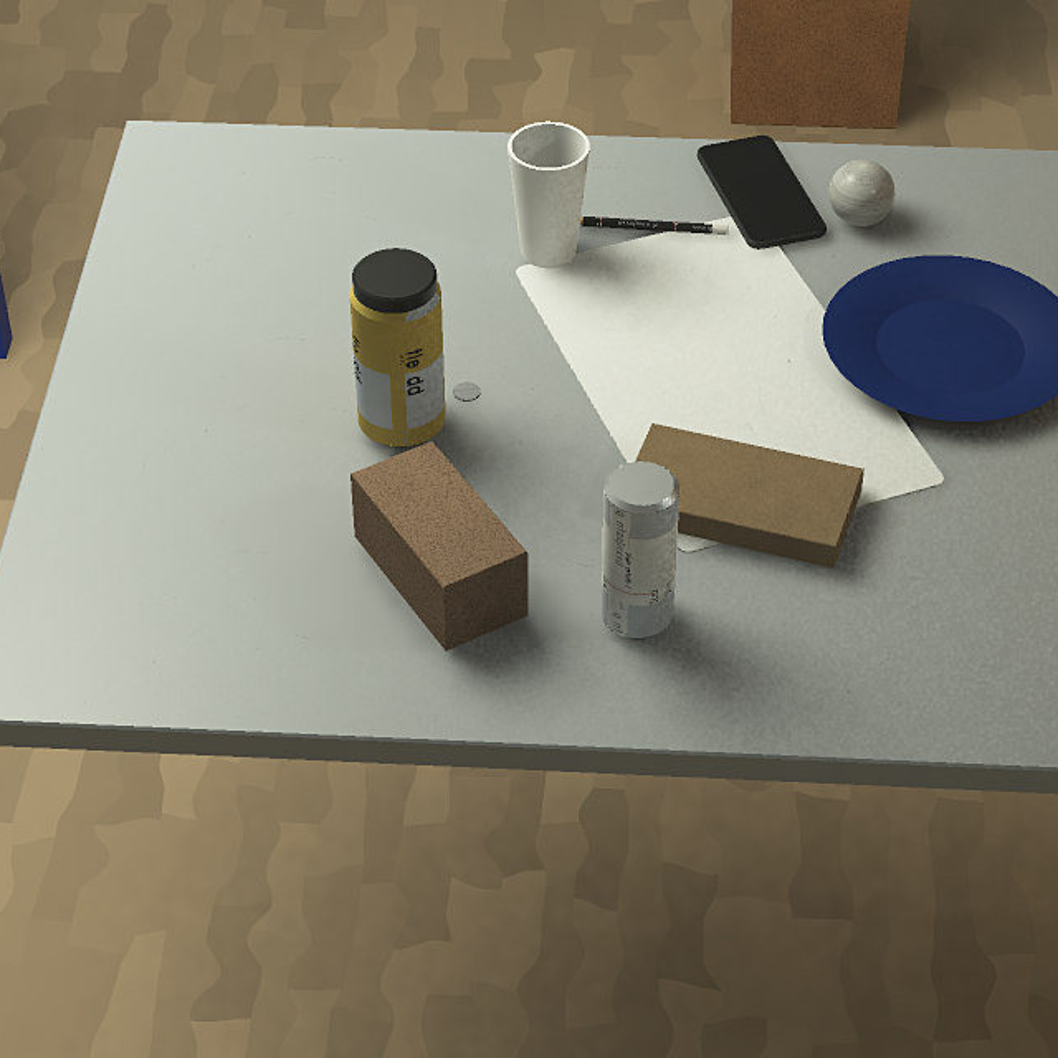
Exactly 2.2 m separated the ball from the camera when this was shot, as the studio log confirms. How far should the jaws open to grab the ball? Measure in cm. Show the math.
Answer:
Distance from the camera ≈ 220.0 cm (as stated)
Edge pixels: (829, 193), (895, 193)
Size in the image = 895 − 829 = 66 px
Focal length ≈ 2610 px
Actual size = distance from the camera × size in the image / focal length = 220.0 × 66 / 2610 = 5.6 cm
